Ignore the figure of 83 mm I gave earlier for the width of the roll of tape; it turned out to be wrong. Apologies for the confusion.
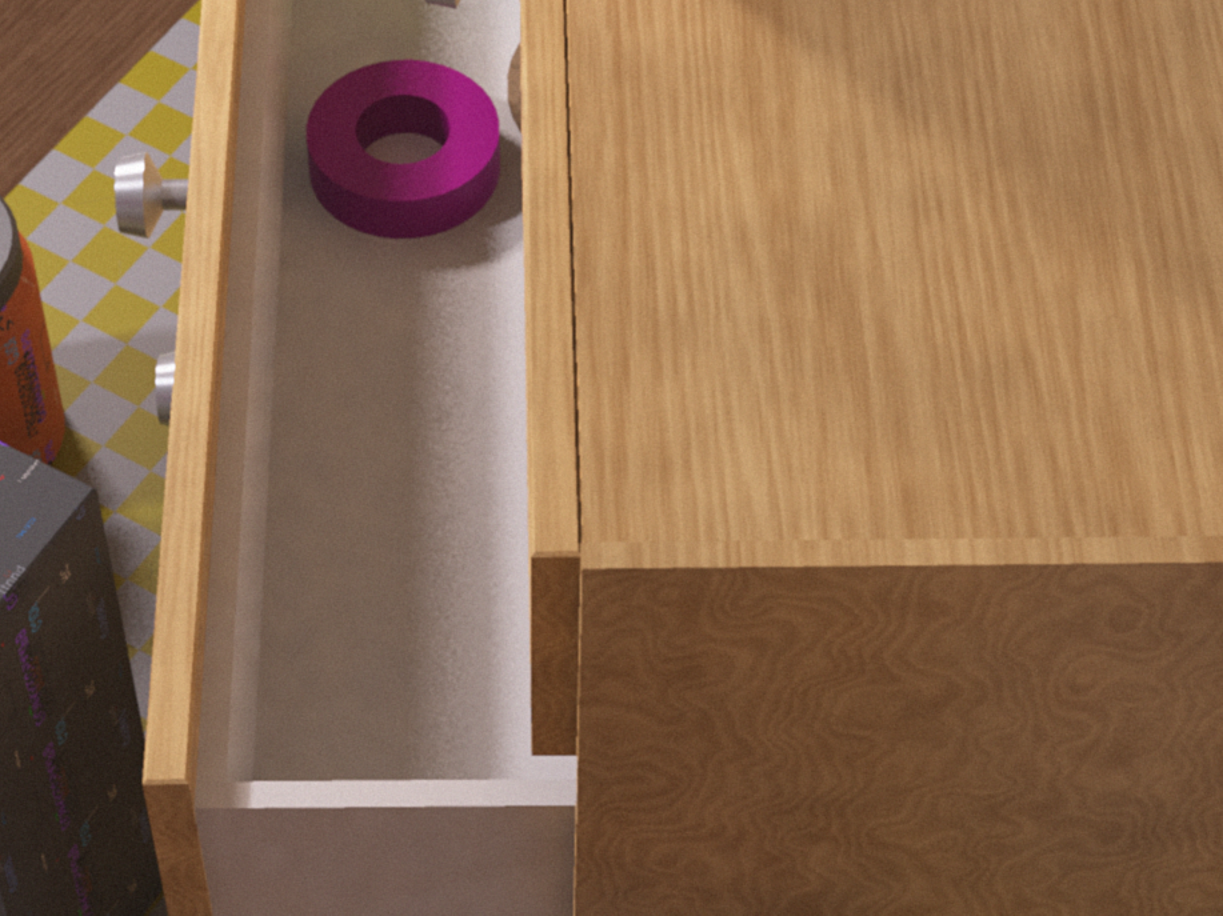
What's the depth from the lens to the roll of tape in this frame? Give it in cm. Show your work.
Physical size ≈ 6.4 cm
Edges: (307, 149), (499, 149)
Size in pixels = 499 − 307 = 192 px
Focal length ≈ 3010 px
Distance from the camera = focal length × physical size / size in pixels = 3010 × 6.4 / 192 = 100.3 cm
